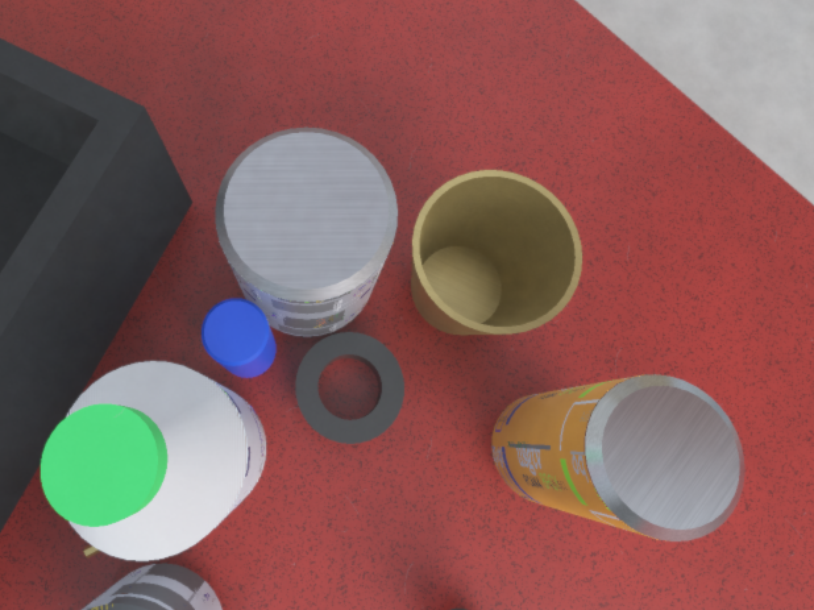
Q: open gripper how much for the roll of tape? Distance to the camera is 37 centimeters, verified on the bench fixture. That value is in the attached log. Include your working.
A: Depth ≈ 37.0 cm (from the question)
Edge pixels: (310, 349), (388, 426)
Span in pixels = sqrt((388 - 310)^2 + (426 - 349)^2) = 110 px
Focal length ≈ 700 px
True span = depth * span in pixels / focal length = 37.0 * 110 / 700 = 5.8 cm
